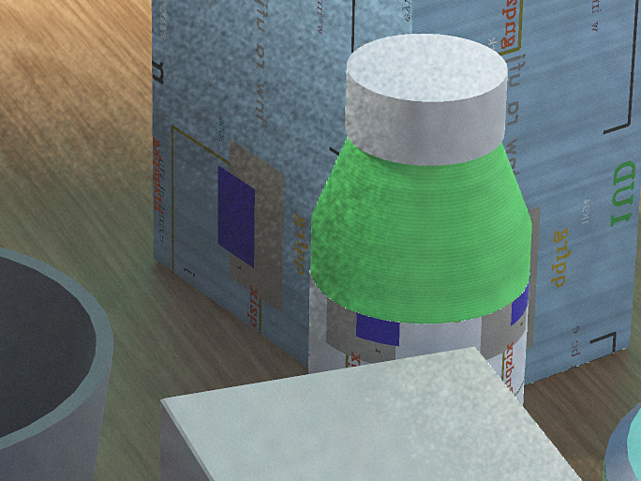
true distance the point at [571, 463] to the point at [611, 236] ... 5.5 centimeters
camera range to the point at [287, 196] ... 72.4 centimeters
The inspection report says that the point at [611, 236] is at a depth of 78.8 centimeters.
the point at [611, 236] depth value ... 78.8 centimeters
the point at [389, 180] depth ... 67.2 centimeters
